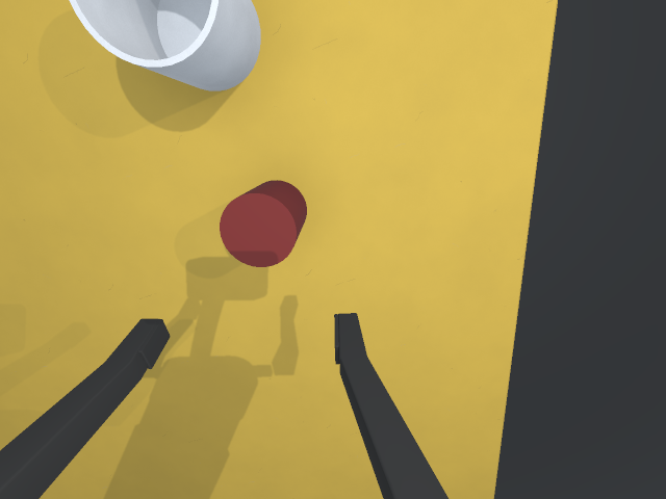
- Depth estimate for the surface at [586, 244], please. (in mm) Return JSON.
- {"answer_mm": 1214}
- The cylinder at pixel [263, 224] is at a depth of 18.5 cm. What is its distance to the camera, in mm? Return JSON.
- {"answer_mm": 185}
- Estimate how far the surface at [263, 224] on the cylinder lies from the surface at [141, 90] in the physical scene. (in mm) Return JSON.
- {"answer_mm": 142}
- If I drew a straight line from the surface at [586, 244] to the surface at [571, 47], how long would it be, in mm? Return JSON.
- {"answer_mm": 718}
